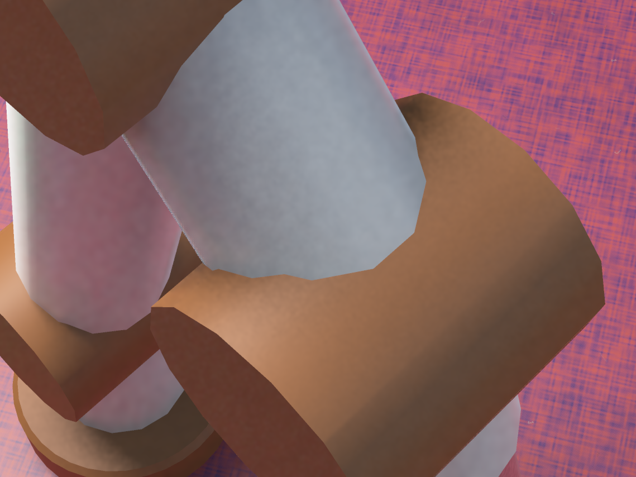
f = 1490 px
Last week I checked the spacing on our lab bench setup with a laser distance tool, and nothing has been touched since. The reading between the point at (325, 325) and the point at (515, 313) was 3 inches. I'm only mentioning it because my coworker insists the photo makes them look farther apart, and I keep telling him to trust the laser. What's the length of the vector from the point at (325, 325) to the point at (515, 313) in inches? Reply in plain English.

I'll go with the given 3 inches.

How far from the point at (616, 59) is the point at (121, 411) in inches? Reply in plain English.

20.8 inches

